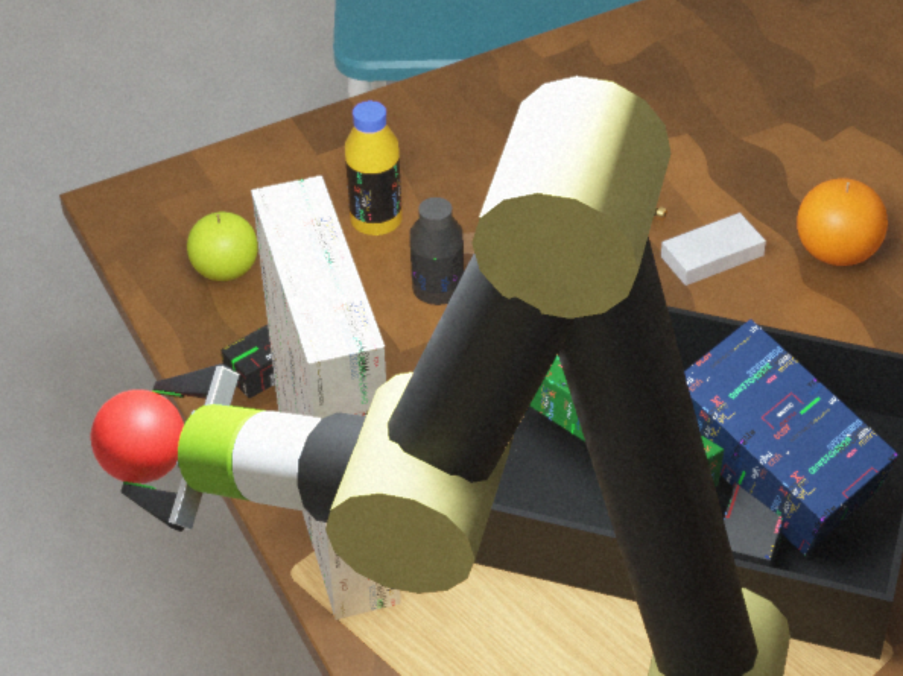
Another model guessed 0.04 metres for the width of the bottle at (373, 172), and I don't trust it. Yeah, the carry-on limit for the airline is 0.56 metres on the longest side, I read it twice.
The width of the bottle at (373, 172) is 0.05 metres.
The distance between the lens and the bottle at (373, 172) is 1.9 metres.
